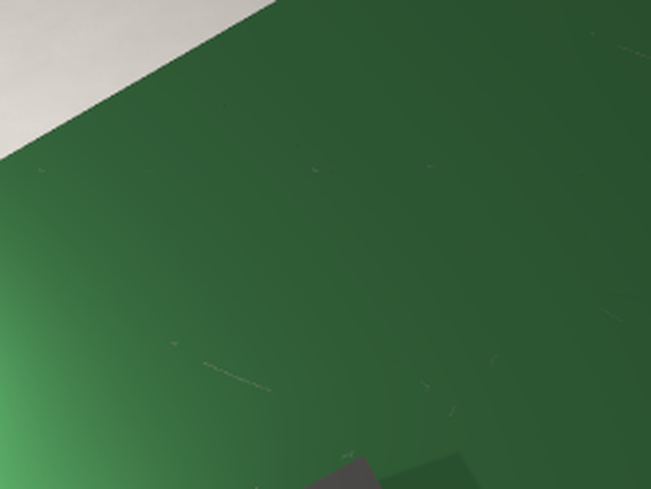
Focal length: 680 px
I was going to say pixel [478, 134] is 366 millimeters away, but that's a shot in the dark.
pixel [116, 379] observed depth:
215 millimeters
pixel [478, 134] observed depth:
260 millimeters
